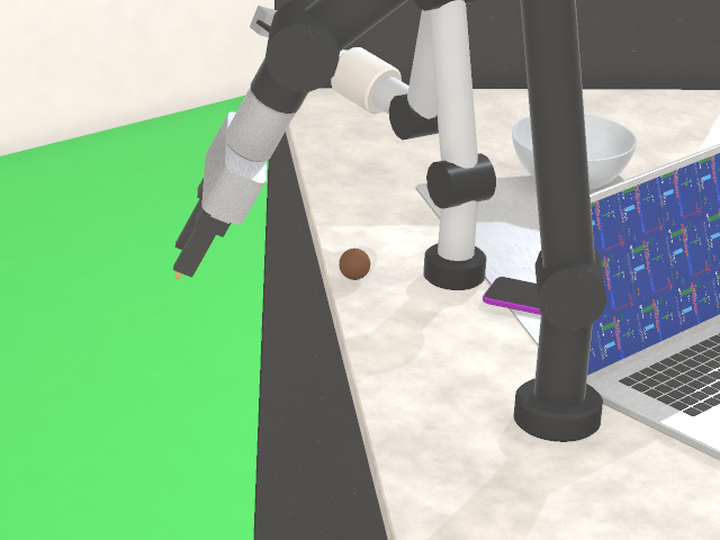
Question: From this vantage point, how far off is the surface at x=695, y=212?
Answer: Its depth is about 3.02 m.

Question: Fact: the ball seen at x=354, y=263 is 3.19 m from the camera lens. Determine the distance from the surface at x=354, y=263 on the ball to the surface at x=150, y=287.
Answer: I get 2.08 m.

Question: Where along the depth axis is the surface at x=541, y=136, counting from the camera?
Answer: The camera is 2.72 m from the surface at x=541, y=136.

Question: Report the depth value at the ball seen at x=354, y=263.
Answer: It's 3.19 m.

